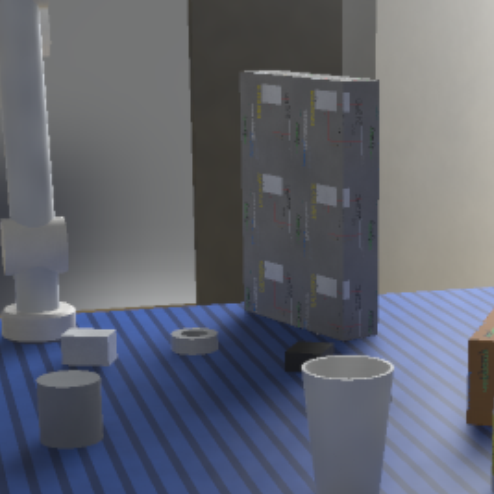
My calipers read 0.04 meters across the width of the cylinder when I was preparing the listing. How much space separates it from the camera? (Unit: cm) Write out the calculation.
Real size ≈ 4.0 cm (from the question)
Endpoints: (40, 410), (101, 407)
Apparent size = √((101 − 40)² + (410 − 407)²) = 61 px
Focal length ≈ 1360 px
Distance = focal length × real size / apparent size = 1360 × 4.0 / 61 = 89.2 cm
